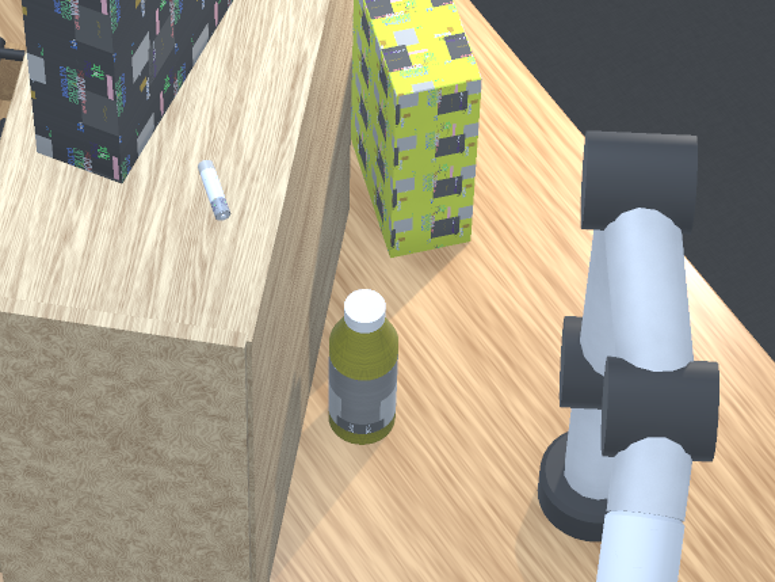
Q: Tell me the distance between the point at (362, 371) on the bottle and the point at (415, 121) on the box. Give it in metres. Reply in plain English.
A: About 0.19 metres apart.
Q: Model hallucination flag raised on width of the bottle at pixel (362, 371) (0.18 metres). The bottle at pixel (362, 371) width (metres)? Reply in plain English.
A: 0.05 metres, roughly.
